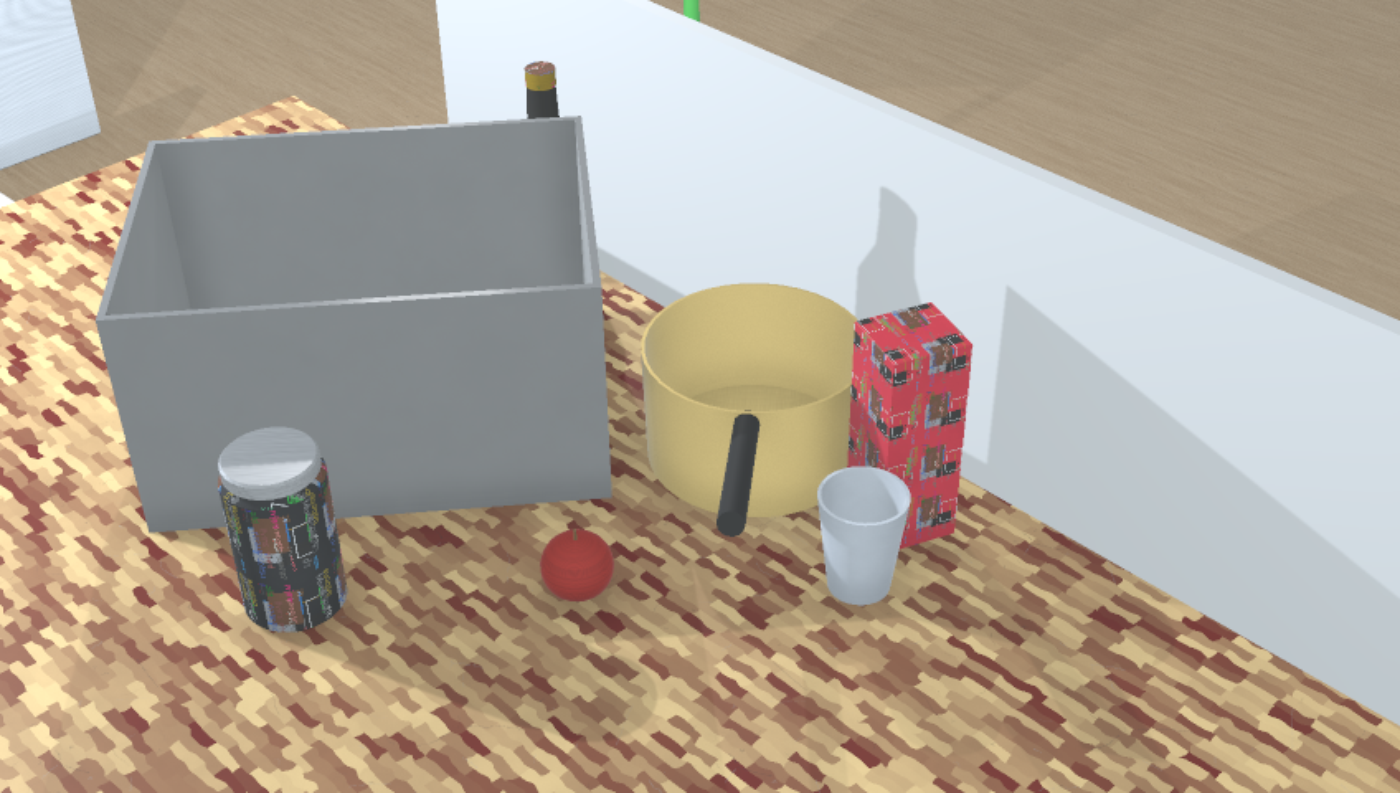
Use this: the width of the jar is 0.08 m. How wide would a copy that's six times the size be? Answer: That would be 0.48 m.
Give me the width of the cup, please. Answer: 0.06 m
